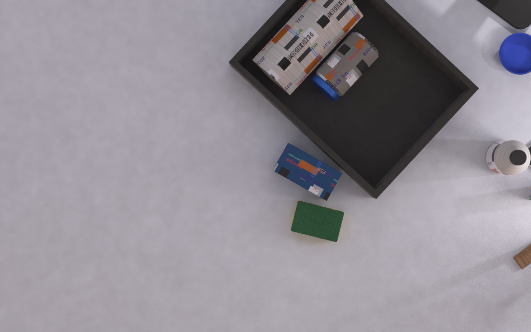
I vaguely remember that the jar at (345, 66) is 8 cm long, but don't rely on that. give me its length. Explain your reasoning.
Distance from the camera ~ 206.0 cm
Edge pixels: (321, 91), (368, 41)
Apparent span = sqrt((368 - 321)**2 + (91 - 41)**2) = 69 px
Focal length ~ 1040 px
Physical span = distance from the camera * apparent span / focal length = 206.0 * 69 / 1040 = 13.7 cm
